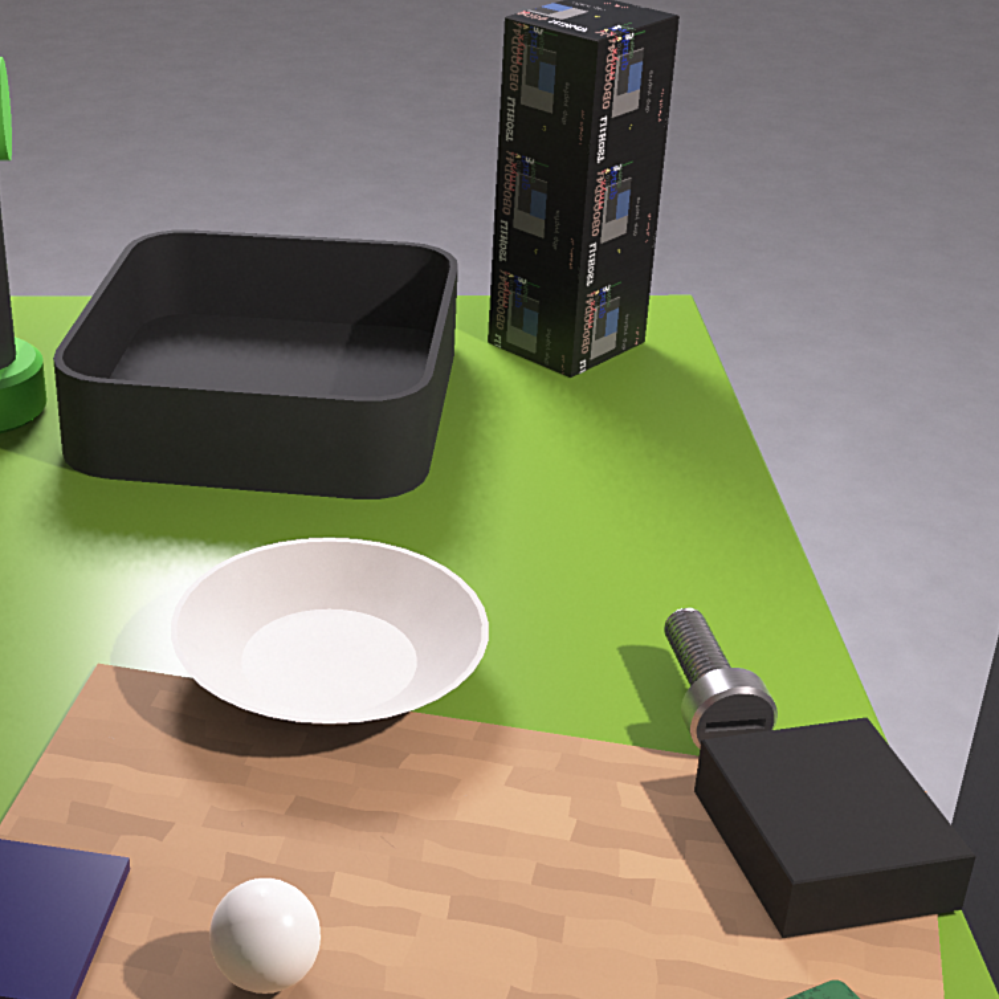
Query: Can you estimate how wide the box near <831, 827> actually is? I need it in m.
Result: About 0.082 m.
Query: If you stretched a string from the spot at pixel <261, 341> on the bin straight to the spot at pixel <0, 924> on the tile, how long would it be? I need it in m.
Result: Looks like 0.527 m.
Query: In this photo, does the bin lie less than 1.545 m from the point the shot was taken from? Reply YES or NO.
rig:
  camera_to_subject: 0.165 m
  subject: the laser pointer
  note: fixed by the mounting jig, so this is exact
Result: YES.
